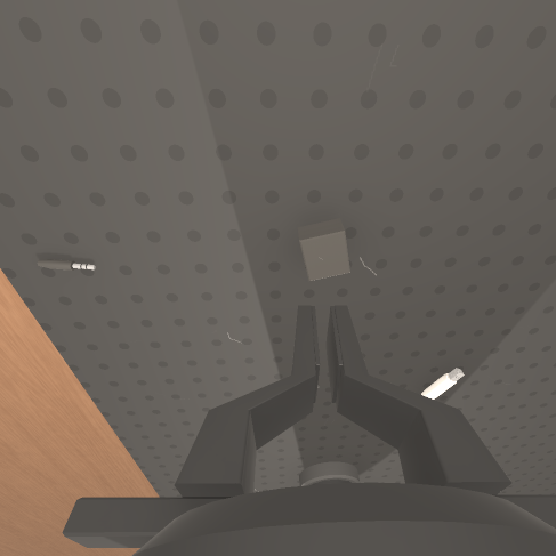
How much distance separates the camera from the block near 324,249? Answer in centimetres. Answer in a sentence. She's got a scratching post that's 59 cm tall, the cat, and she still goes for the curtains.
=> Relative to the camera, the block near 324,249 sits at a depth of 20.2 cm.
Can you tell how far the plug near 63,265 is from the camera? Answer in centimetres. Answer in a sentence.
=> The plug near 63,265 has a depth from the camera of 22.3 cm.
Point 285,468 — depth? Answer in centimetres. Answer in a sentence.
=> Measured from the camera, point 285,468 is 44.6 cm away.
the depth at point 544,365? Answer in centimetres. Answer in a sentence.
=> The camera sees point 544,365 at a depth of 31.5 cm.
